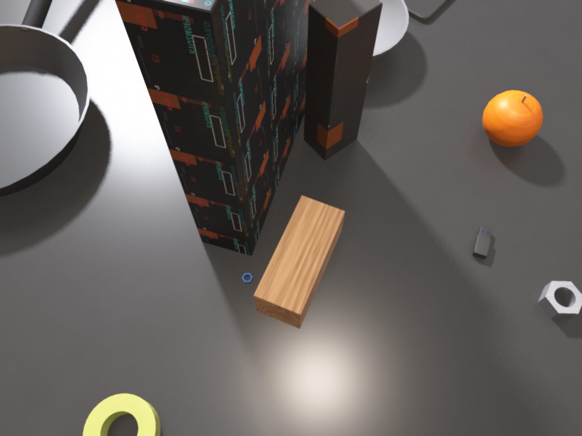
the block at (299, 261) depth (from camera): 0.484 metres
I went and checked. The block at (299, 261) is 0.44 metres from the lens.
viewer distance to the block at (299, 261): 0.44 metres
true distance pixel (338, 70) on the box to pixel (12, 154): 0.347 metres
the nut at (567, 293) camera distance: 0.463 metres
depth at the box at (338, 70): 0.424 metres
